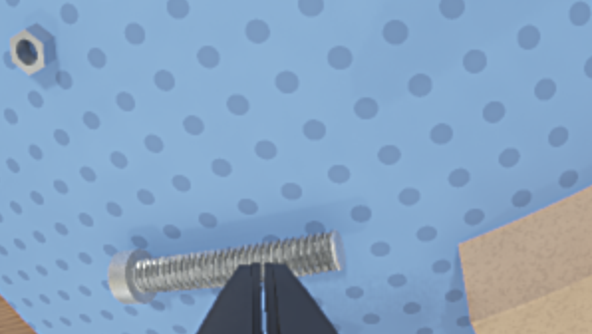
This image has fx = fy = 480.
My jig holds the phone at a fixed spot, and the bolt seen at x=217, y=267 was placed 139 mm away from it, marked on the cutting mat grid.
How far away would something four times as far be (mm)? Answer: 556 mm
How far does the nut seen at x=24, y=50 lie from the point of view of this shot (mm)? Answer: 121 mm
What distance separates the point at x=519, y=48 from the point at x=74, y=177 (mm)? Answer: 138 mm
